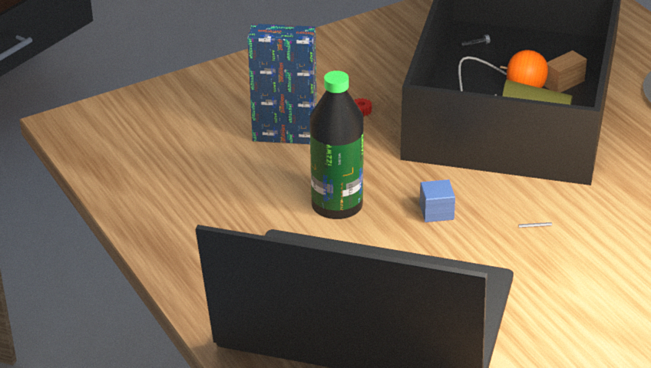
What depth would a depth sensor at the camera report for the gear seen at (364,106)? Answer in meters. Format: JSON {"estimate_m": 2.21}
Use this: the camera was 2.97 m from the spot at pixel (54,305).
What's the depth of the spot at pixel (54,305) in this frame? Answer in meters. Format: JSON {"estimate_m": 2.97}
